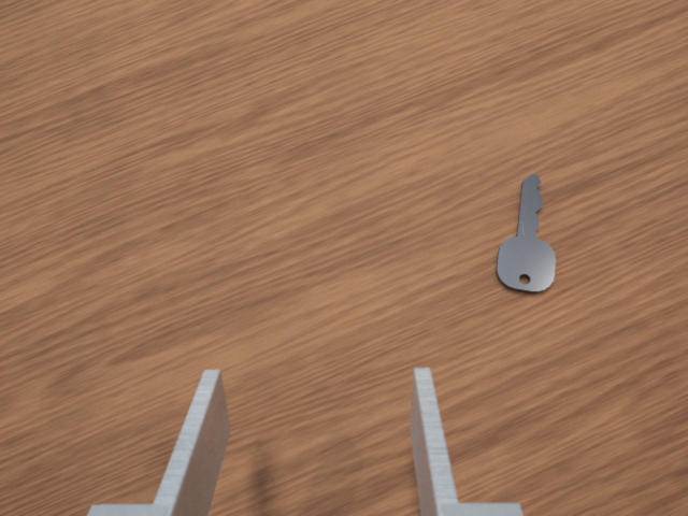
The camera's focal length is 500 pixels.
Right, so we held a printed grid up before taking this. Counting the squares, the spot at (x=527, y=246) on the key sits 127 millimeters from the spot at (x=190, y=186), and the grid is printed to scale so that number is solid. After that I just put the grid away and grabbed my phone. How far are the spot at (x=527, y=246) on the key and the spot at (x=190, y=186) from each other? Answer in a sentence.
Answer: In the real scene, the spot at (x=527, y=246) on the key and the spot at (x=190, y=186) are separated by 127 millimeters, point to point.
